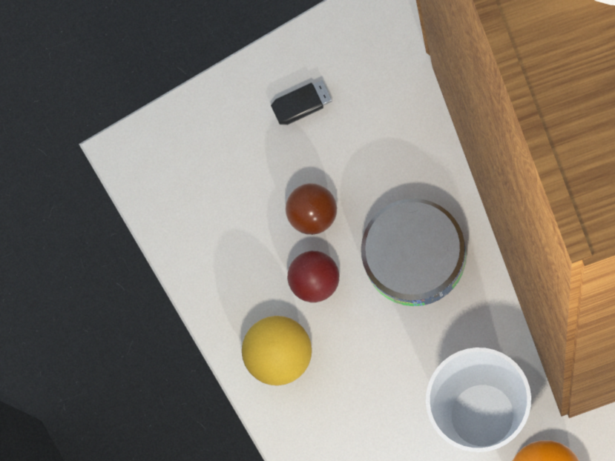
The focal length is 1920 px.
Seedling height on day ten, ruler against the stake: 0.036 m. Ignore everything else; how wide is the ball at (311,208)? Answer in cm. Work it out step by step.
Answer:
Distance: about 156.7 cm
Opposite edges: (293, 190), (329, 226)
Apparent span = sqrt((329 - 293)^2 + (226 - 190)^2) = 51 px
True span = distance * apparent span / focal length = 156.7 * 51 / 1920 = 4.2 cm
